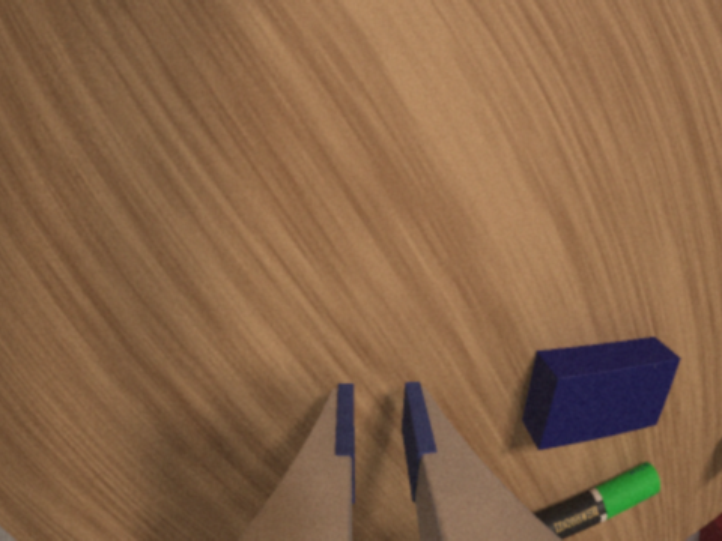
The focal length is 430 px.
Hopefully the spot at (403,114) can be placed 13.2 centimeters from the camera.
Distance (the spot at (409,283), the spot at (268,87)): 7.1 centimeters
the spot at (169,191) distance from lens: 11.8 centimeters
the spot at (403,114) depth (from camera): 11.5 centimeters
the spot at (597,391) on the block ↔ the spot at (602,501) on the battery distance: 7.9 centimeters
